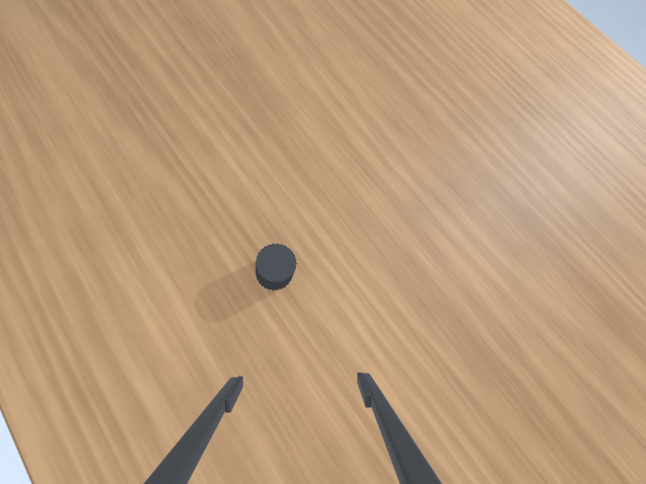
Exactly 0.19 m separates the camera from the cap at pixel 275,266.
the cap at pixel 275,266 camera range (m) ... 0.19
